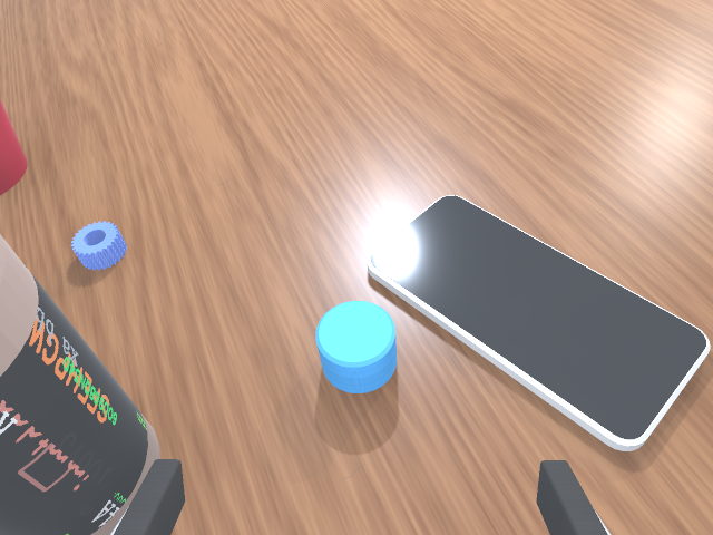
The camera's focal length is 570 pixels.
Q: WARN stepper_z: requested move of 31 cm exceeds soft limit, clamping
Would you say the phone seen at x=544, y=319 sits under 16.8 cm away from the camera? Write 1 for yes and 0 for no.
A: 0
